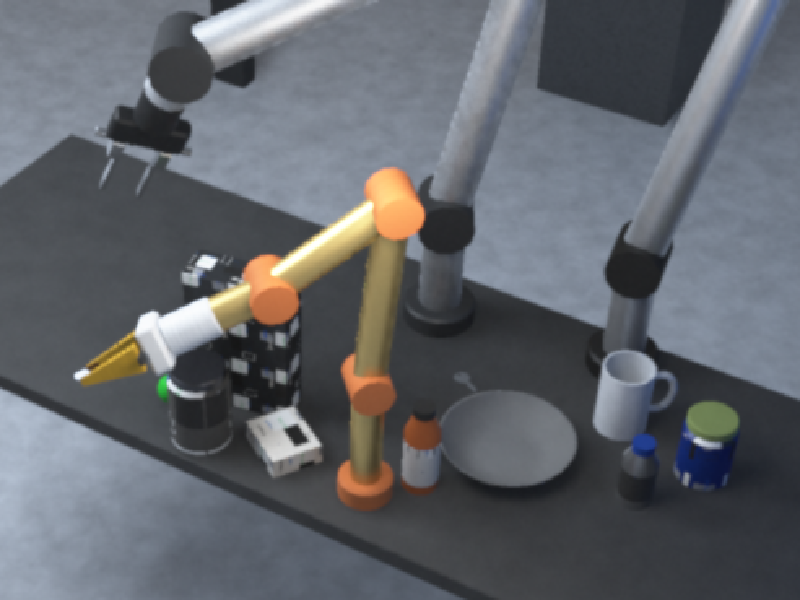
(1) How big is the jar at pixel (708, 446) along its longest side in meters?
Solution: 0.12 m
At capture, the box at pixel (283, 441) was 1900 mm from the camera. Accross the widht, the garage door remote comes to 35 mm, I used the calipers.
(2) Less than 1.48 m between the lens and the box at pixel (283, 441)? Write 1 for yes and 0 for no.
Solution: 0
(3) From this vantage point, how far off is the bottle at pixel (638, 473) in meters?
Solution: 1.82 m
